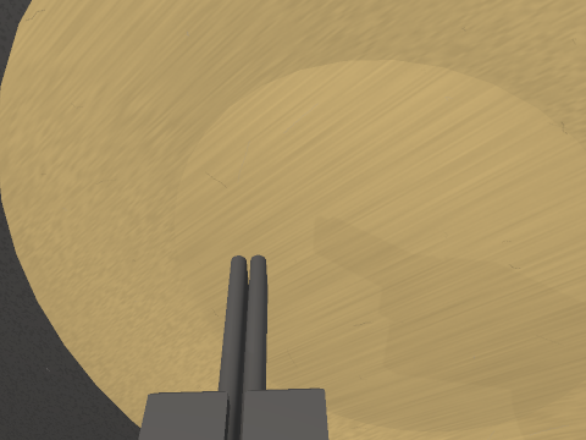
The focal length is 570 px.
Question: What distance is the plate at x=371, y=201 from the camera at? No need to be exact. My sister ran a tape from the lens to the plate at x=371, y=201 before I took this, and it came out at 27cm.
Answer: 27cm

